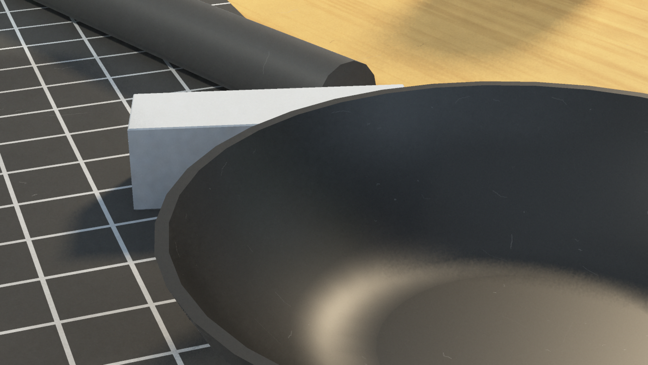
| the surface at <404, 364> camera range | 29 cm |
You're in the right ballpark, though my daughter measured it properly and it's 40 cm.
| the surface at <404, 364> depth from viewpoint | 40 cm |
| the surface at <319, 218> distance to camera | 45 cm |
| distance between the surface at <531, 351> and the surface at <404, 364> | 4 cm |
